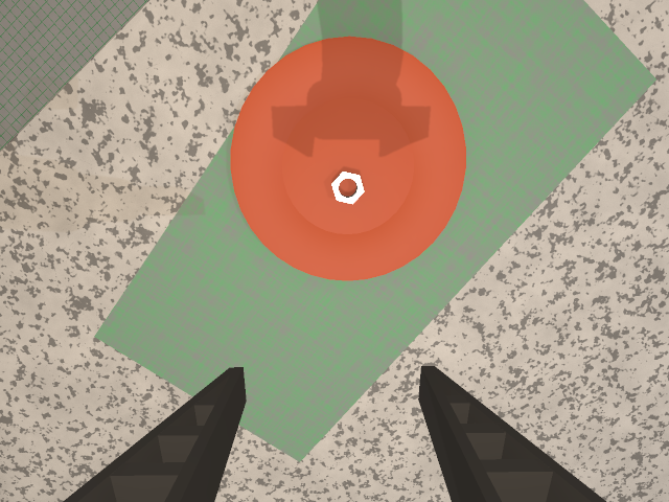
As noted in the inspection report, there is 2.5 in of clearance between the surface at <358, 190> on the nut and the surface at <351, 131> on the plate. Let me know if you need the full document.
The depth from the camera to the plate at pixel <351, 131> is 13.5 in.
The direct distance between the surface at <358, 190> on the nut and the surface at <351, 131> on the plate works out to 2.5 in.
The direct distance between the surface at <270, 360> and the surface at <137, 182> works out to 10.3 in.
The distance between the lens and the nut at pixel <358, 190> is 13.5 in.
